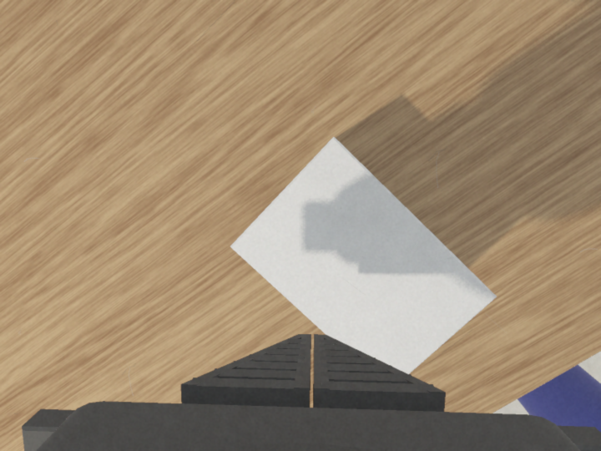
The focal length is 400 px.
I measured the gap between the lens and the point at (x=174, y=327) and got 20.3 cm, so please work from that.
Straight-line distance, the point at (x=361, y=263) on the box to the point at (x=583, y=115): 12.9 cm.
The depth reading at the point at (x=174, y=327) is 20.3 cm.
